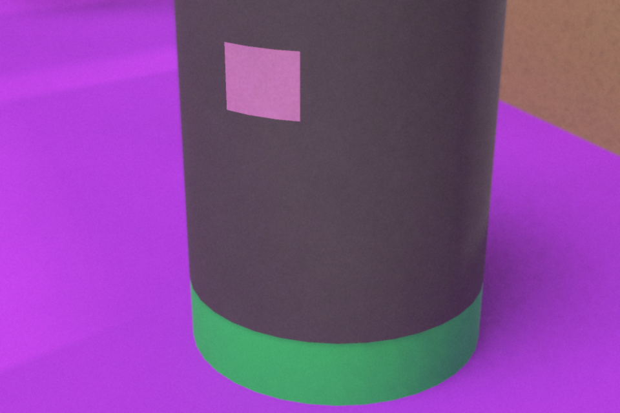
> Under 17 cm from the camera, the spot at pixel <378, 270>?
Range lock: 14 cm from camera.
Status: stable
Yes.
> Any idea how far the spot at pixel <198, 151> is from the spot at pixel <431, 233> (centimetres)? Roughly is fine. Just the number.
4
